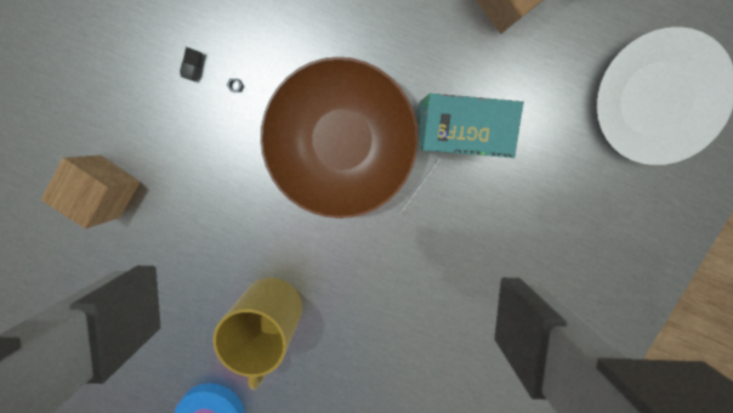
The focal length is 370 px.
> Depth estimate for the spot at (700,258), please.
About 454 mm.
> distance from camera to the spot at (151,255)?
About 472 mm.
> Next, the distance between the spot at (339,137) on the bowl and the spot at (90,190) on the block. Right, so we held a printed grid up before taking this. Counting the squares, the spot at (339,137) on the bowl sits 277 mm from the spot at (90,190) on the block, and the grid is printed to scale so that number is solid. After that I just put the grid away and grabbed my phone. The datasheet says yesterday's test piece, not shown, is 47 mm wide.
277 mm.
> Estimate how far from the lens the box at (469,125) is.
About 347 mm.
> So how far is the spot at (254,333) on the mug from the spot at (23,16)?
About 459 mm.
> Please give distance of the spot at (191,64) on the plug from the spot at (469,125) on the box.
About 310 mm.
